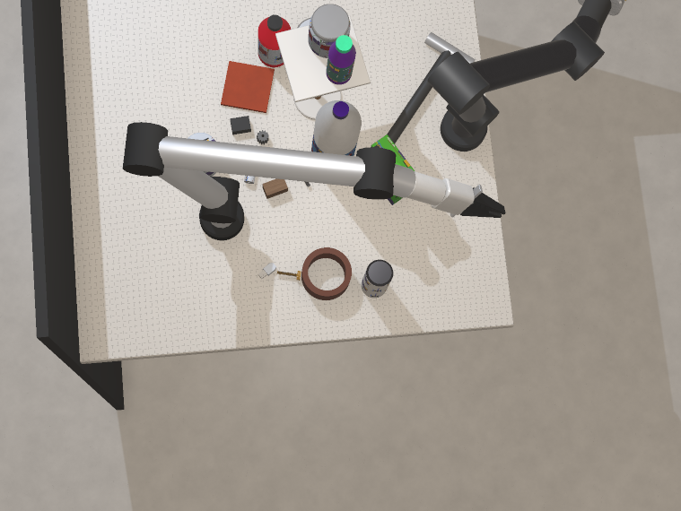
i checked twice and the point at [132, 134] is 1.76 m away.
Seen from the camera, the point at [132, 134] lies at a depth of 1.76 m.
